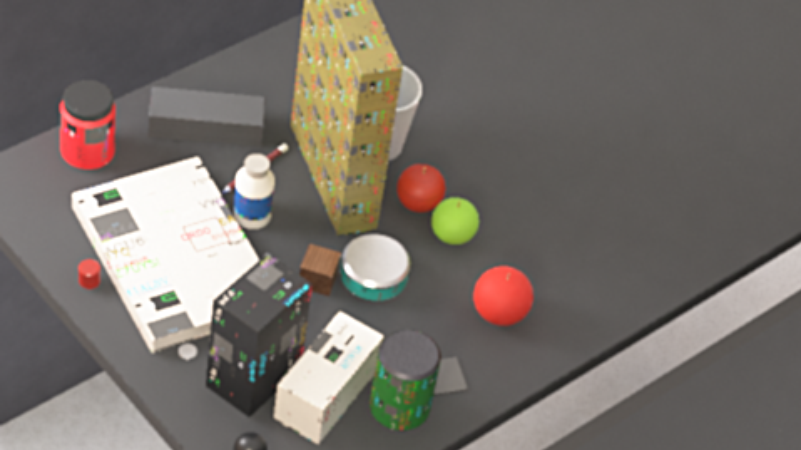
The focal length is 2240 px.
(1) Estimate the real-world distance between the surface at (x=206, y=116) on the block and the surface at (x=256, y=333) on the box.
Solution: 0.46 m
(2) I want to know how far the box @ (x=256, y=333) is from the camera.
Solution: 2.53 m
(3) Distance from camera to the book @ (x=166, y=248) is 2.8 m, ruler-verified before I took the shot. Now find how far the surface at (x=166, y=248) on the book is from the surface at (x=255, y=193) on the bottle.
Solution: 0.13 m
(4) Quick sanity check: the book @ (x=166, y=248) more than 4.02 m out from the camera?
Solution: No
